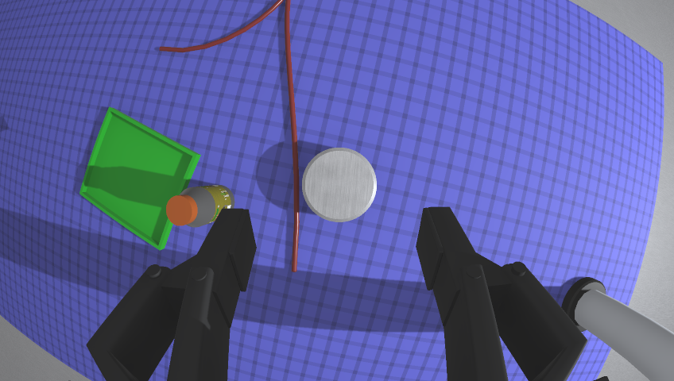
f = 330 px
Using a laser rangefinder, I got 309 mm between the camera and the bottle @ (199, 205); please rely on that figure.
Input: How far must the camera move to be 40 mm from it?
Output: 269 mm
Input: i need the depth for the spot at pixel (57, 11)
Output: 391 mm
